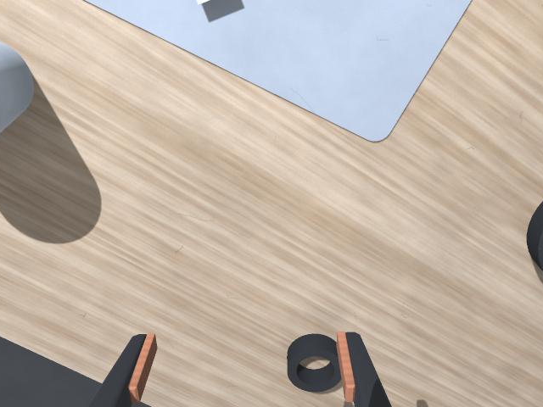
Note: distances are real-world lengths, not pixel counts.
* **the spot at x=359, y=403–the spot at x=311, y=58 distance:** 25 centimeters
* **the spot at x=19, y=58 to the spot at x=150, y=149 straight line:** 10 centimeters
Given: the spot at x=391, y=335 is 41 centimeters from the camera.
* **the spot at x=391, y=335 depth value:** 41 centimeters
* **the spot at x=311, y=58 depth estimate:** 31 centimeters
